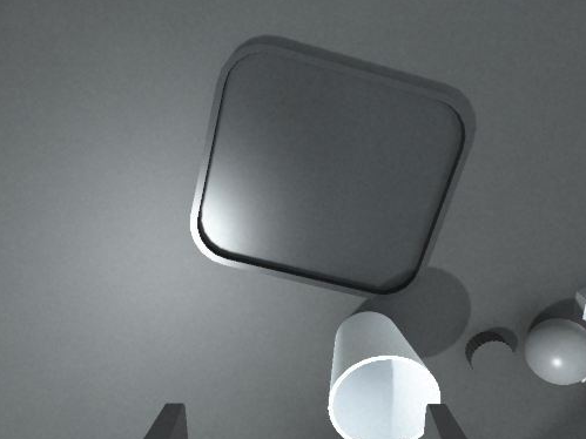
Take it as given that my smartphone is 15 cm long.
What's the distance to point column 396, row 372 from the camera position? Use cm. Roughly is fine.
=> Approx. 44 cm
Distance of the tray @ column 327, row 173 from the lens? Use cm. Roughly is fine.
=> Approx. 42 cm
